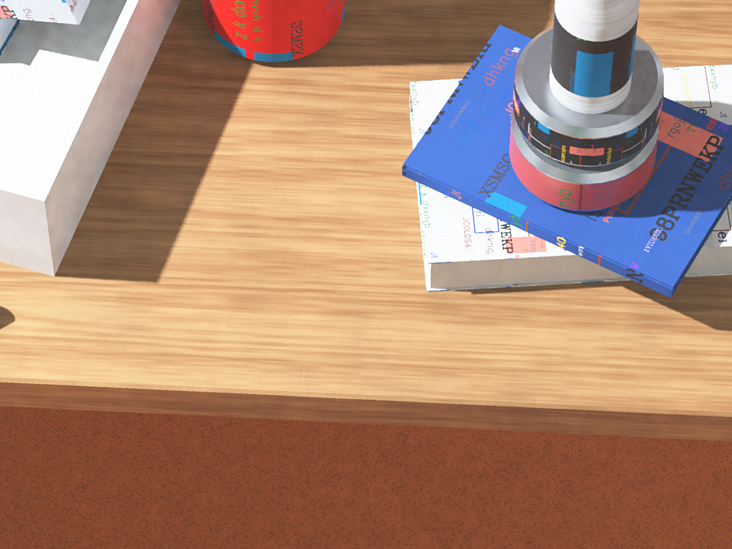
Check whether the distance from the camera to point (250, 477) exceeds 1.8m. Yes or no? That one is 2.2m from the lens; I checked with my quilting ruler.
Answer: yes
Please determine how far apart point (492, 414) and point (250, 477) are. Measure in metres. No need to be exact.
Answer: 0.6m
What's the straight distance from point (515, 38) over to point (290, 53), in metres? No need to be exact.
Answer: 0.1m
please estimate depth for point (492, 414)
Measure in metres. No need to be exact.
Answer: 1.6m
